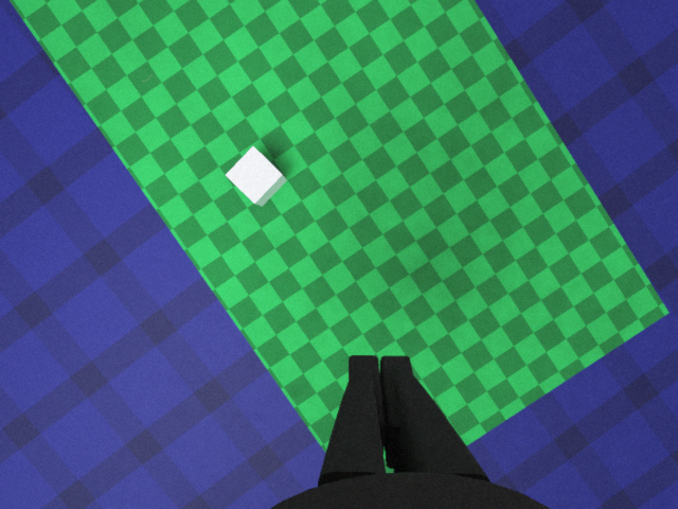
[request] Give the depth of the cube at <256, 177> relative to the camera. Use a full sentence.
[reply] In camera coordinates, the cube at <256, 177> has a depth of 19.9 cm.
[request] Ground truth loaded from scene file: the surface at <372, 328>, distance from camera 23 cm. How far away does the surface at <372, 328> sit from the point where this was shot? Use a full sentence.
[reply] Seen from the camera, the surface at <372, 328> lies at a depth of 23 cm.
